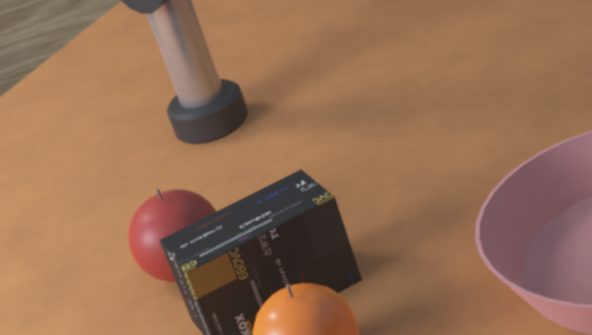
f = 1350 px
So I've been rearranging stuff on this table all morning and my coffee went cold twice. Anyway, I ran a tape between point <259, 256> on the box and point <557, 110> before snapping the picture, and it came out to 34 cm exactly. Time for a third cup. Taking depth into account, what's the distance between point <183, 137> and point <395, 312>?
It comes to 41.2 cm.
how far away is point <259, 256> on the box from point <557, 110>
I'll go with the given 34 cm.
